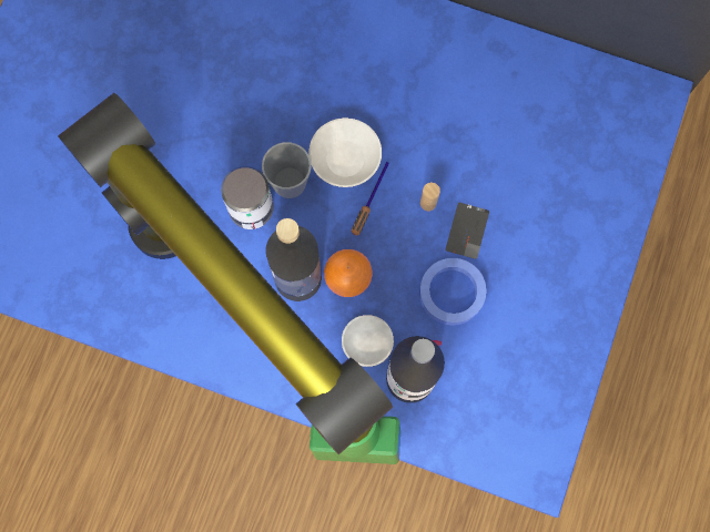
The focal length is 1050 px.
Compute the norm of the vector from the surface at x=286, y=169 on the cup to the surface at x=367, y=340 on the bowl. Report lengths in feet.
about 1 foot
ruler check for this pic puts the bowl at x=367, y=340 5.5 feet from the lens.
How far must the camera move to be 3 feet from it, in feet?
2.5 feet
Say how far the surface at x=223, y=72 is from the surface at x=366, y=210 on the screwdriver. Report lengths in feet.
about 1.1 feet
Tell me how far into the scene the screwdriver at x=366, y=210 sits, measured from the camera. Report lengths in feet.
about 5.6 feet
